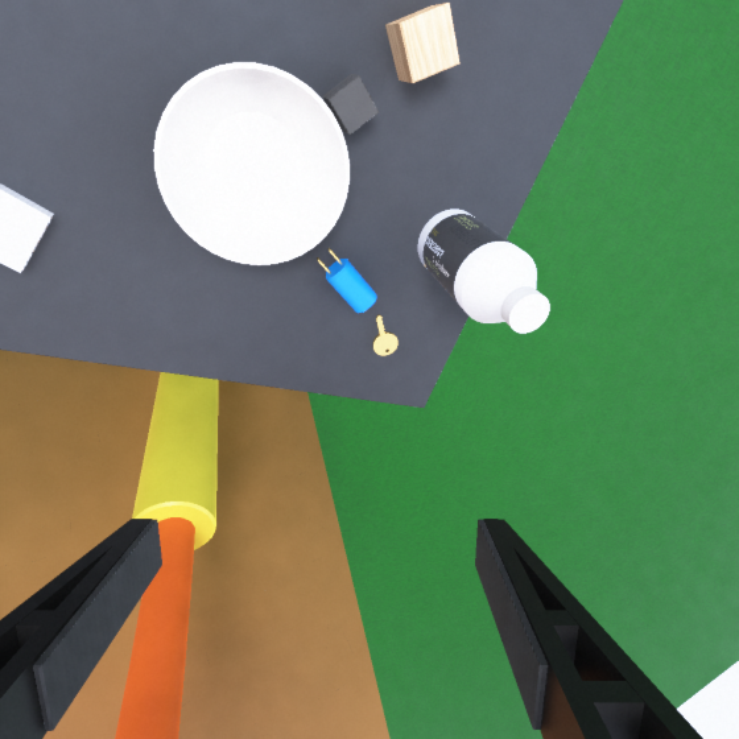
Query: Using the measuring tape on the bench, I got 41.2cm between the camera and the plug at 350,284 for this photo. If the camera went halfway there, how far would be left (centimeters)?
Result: 20.6cm
